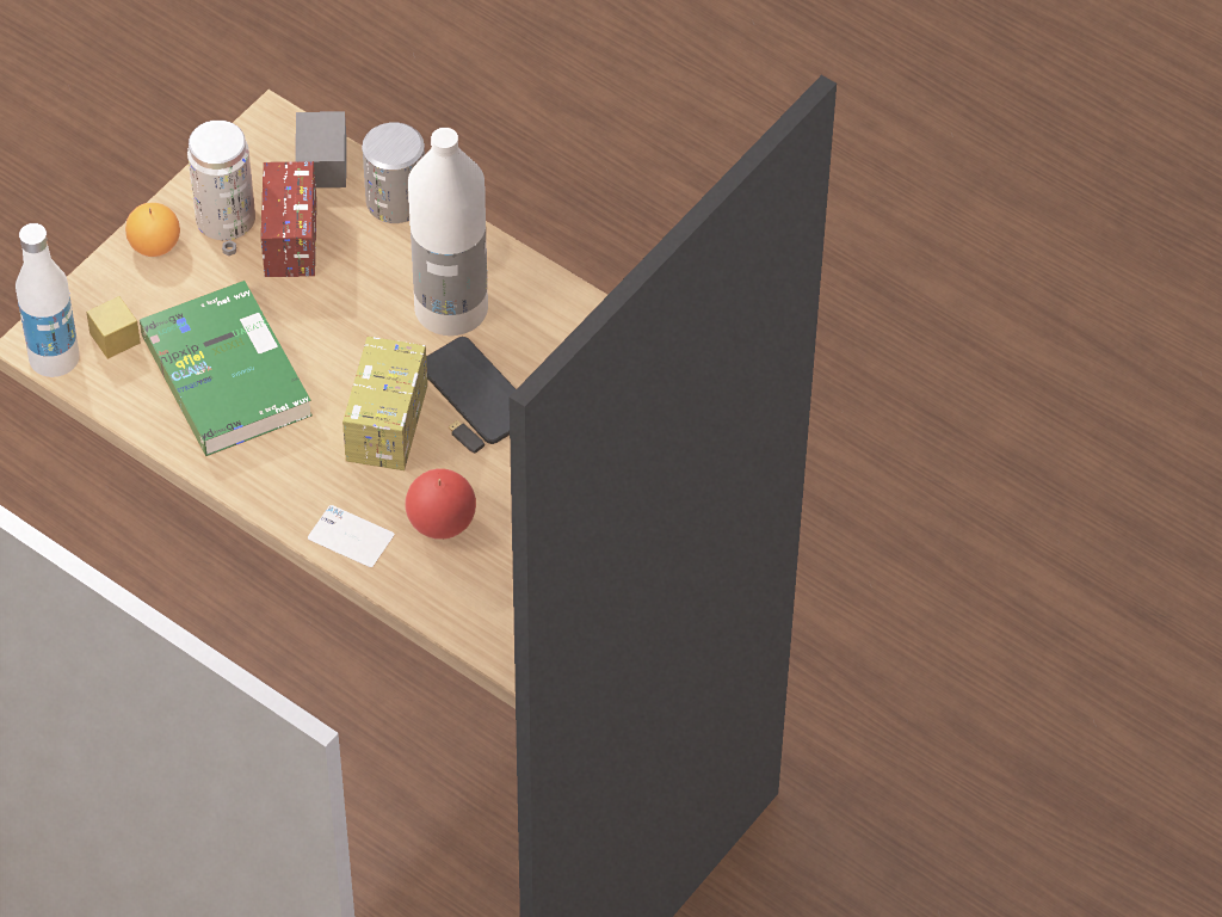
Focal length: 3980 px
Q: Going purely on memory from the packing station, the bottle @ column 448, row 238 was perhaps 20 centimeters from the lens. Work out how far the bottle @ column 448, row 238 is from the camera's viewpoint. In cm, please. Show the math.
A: Physical span ≈ 8.7 cm
Opposite edges: (410, 233), (485, 229)
Span in pixels = √((485 - 410)² + (233 - 229)²) = 75 px
Depth = focal length × physical span / span in pixels = 3980 × 8.7 / 75 = 461.7 cm
